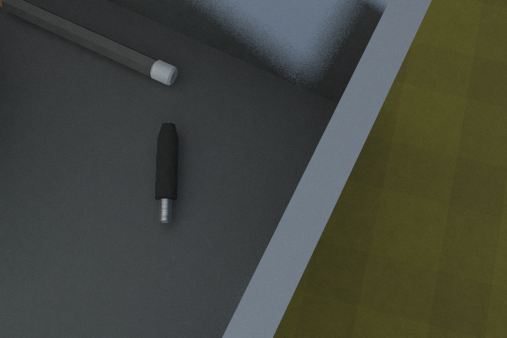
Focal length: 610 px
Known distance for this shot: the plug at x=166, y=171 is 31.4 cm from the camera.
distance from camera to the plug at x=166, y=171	31.4 cm
